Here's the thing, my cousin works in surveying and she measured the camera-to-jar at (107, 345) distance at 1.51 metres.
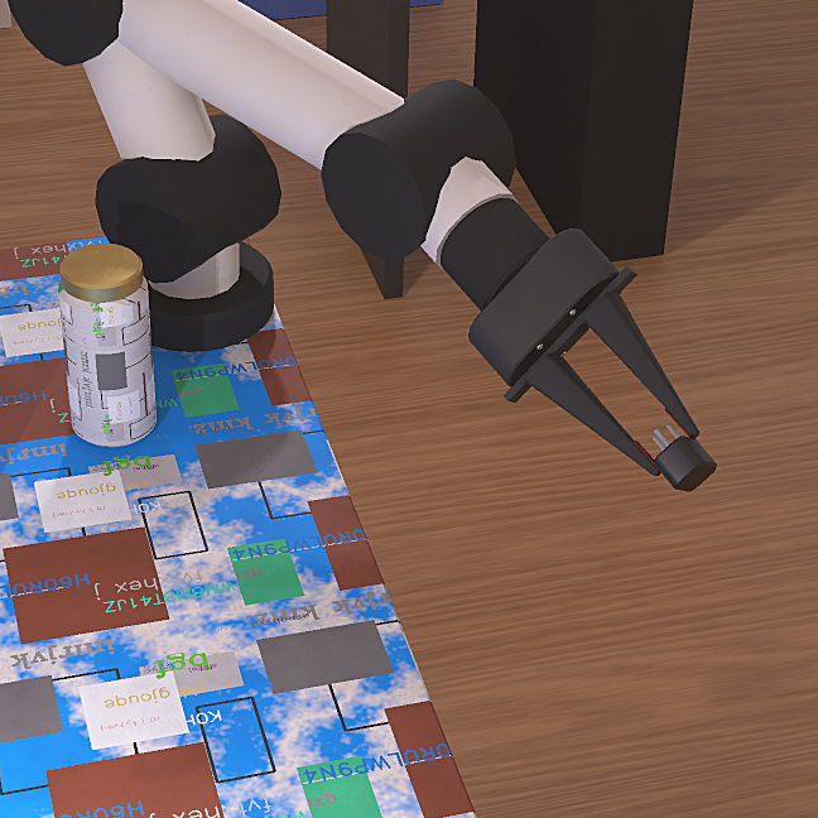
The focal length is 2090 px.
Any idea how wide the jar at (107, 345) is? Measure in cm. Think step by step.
Depth = 151.0 cm (given)
Edge pixels: (65, 349), (150, 340)
Size in pixels = sqrt((150 - 65)^2 + (349 - 340)^2) = 85 px
Actual size = depth * size in pixels / focal length = 151.0 * 85 / 2090 = 6.1 cm
